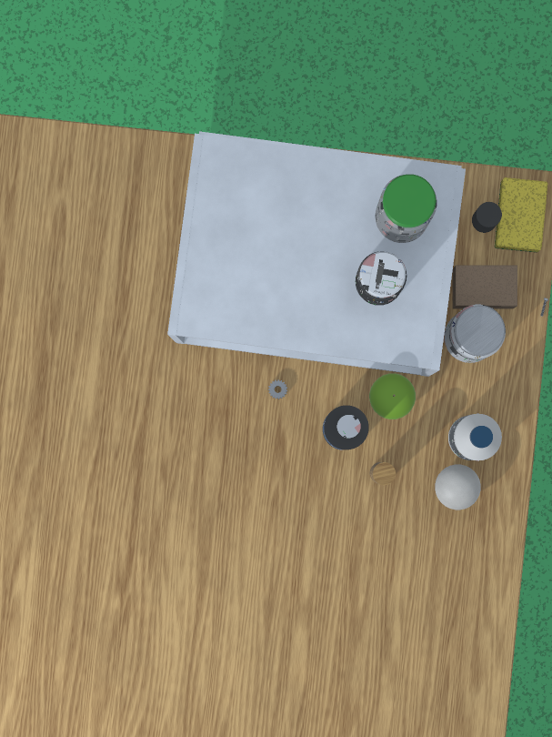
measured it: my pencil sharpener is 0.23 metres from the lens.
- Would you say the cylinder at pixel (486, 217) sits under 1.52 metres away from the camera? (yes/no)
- No
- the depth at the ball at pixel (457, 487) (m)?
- 2.3 metres
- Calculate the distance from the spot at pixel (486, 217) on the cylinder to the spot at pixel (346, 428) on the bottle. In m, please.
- 0.4 metres
